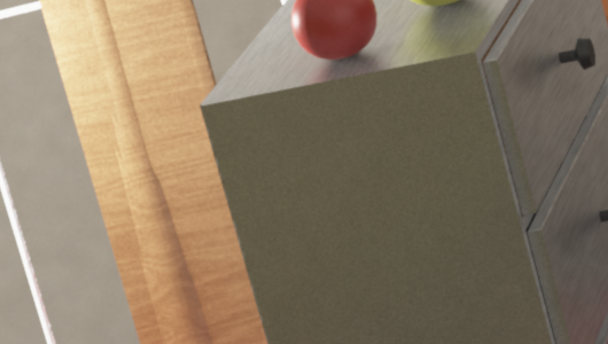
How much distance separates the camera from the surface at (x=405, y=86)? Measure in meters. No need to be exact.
about 3m
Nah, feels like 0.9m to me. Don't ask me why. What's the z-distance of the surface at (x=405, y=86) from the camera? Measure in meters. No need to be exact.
about 3m
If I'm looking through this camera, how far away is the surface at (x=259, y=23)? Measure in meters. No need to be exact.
about 6.3m
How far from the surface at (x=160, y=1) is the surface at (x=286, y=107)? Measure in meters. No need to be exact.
about 0.5m
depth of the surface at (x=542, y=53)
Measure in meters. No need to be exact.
about 3.1m
